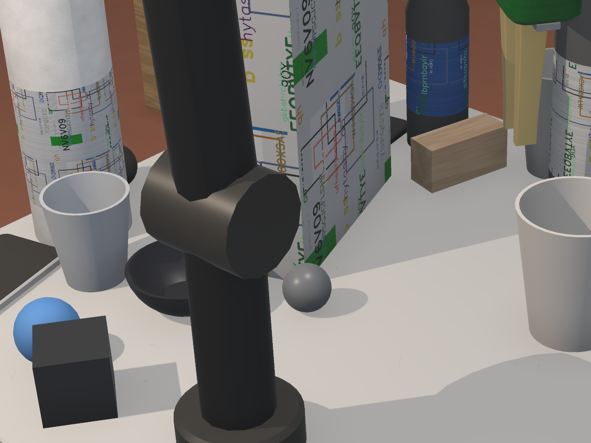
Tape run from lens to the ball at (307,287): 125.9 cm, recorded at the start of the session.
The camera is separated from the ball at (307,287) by 125.9 cm.
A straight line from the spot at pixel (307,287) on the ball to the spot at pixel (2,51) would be 277.2 cm long.
